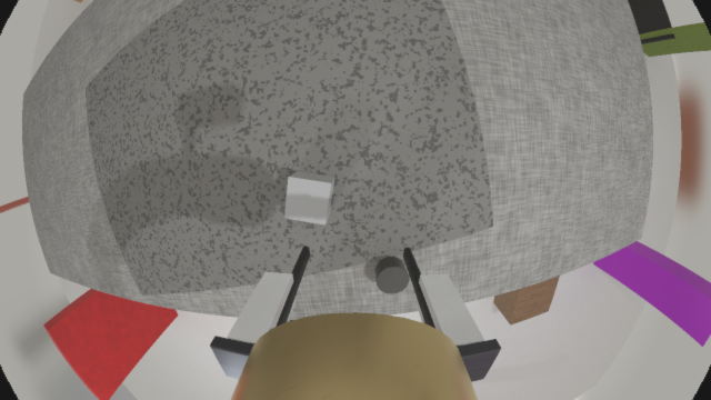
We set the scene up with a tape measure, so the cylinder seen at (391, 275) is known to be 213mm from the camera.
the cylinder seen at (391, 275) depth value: 213mm
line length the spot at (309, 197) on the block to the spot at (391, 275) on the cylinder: 102mm
